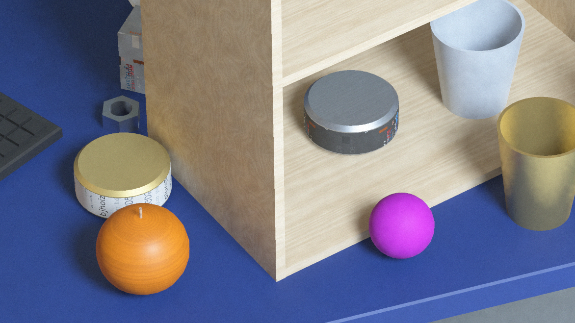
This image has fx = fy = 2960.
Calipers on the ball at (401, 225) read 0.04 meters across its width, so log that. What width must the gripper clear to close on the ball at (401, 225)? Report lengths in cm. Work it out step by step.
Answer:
Physical size = 4.0 cm (from the question)
So the width is 4.0 cm.
